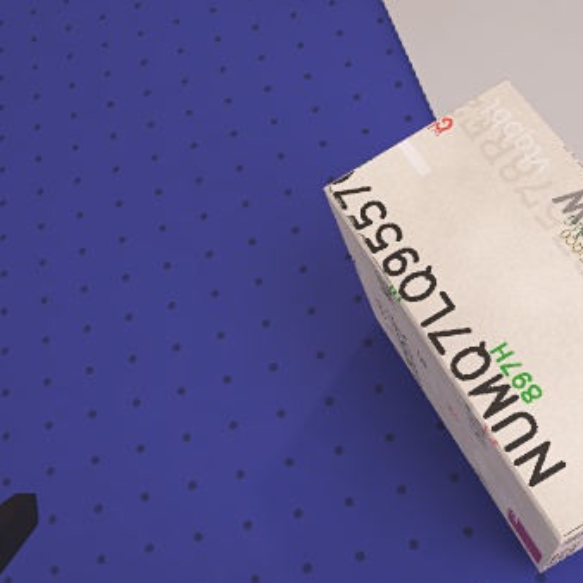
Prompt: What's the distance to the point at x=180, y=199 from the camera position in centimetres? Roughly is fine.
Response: 30 cm

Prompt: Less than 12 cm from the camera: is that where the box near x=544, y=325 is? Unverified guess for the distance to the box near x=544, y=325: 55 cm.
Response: no

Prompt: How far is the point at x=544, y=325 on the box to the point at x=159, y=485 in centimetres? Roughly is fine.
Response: 15 cm

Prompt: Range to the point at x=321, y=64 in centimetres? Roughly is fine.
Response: 31 cm

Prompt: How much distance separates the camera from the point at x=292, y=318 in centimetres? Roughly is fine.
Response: 27 cm

